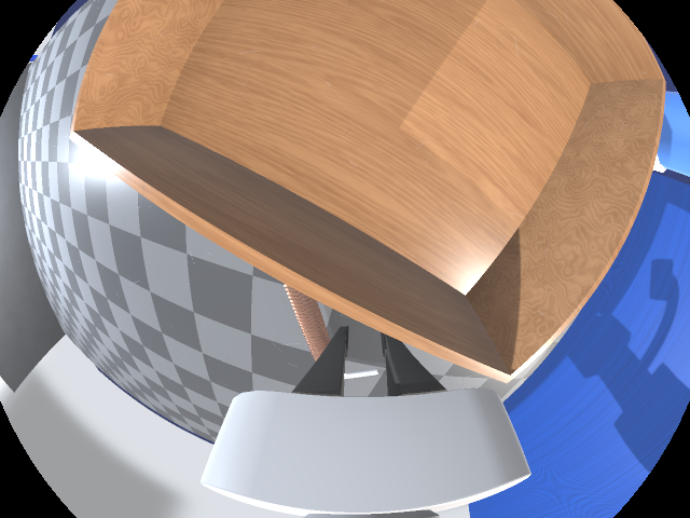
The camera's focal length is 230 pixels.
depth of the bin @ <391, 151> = 10.6 centimetres.
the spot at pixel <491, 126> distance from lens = 9.4 centimetres.
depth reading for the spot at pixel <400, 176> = 11.1 centimetres.
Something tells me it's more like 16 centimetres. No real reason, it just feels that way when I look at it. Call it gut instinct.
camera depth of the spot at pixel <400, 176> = 11.1 centimetres.
